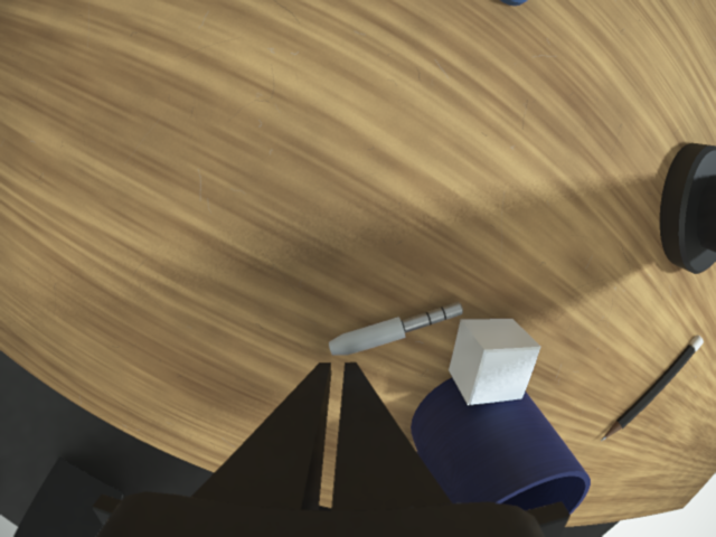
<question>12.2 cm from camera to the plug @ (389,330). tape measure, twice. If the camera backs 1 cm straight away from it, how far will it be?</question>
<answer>Going by the figure you gave, it's 13.2 cm.</answer>
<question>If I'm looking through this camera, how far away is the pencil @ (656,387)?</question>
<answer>Seen from the camera, the pencil @ (656,387) lies at a depth of 16.5 cm.</answer>
